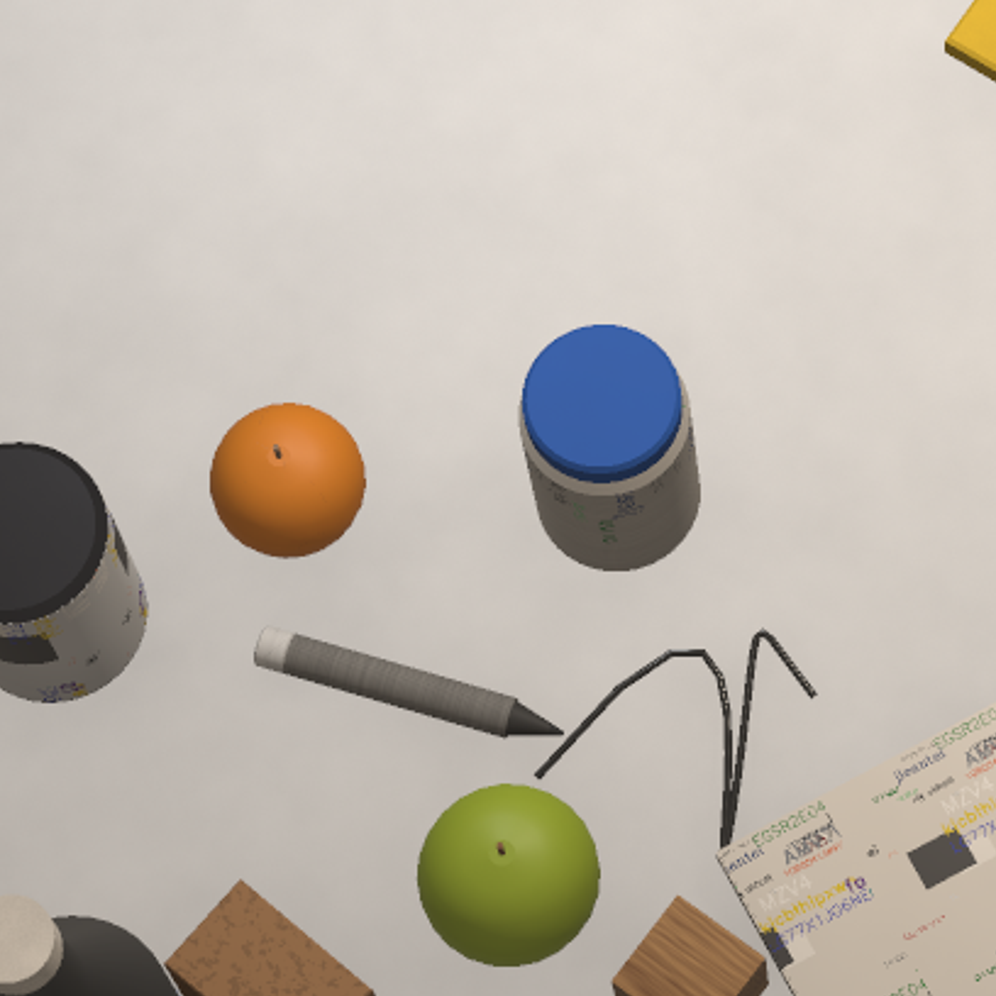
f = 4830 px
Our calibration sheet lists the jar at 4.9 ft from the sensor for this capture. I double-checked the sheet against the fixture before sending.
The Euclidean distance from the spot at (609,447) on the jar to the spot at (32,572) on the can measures 0.6 ft.
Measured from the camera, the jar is 4.9 ft away.
